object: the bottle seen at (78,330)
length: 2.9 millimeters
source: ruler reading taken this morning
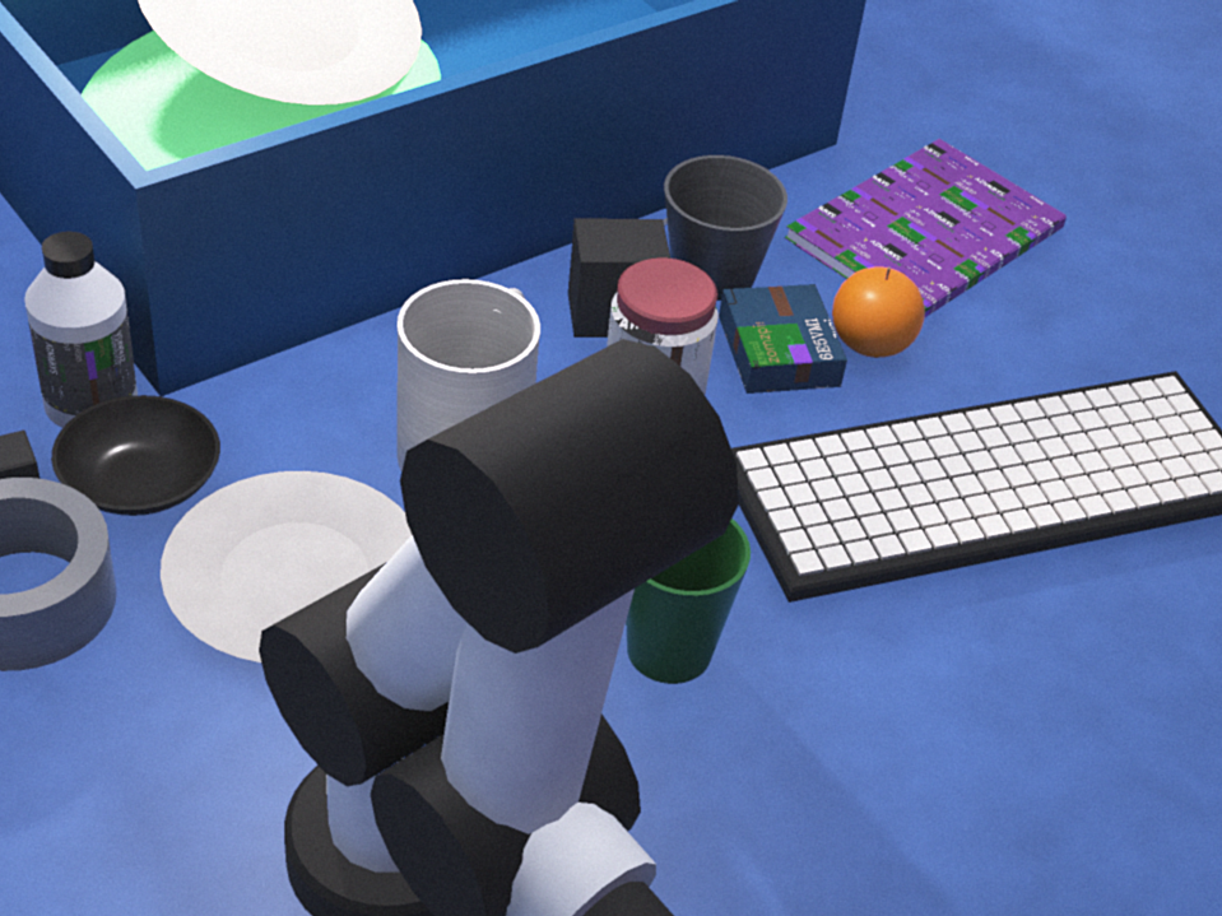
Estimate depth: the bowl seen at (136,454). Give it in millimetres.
It's roughly 1193 millimeters from the lens.
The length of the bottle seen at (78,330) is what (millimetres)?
2.9 millimeters can't be right. It looks like about 114 millimeters.
